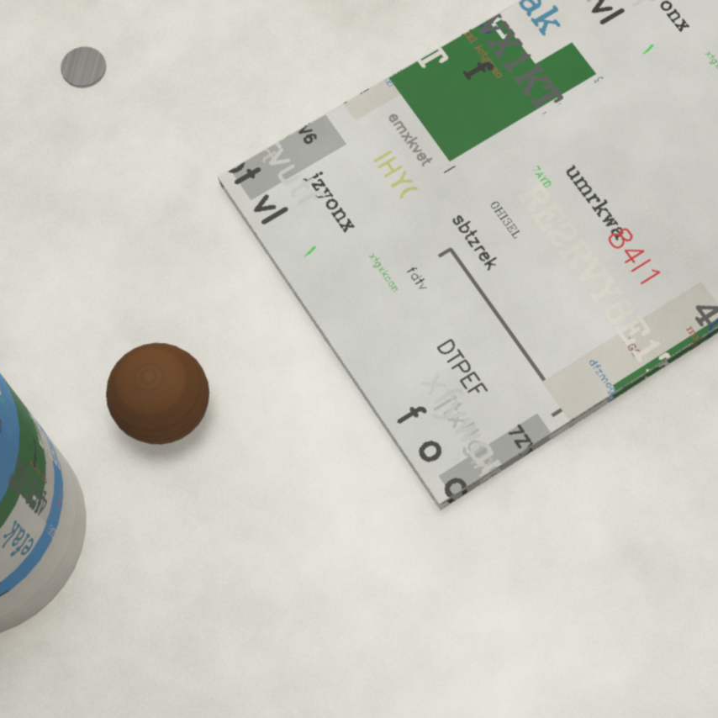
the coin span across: 0.019 metres.
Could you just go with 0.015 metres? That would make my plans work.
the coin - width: 0.019 metres.
